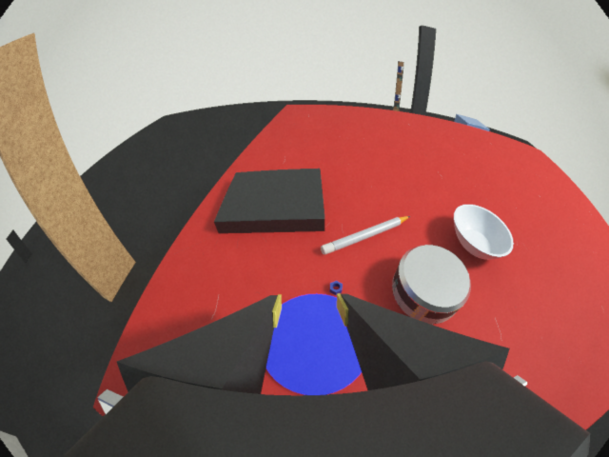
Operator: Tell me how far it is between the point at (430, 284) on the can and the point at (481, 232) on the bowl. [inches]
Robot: 6.9
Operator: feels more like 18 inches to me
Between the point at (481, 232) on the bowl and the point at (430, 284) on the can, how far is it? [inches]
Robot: 6.9
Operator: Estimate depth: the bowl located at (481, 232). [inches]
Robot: 10.9
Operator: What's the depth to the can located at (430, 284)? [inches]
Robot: 7.7
